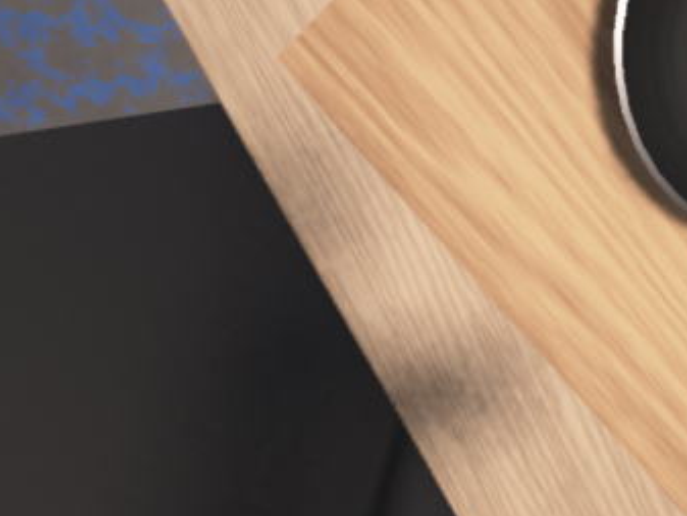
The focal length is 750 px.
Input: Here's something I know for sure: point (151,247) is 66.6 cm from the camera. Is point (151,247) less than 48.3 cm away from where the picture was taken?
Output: no
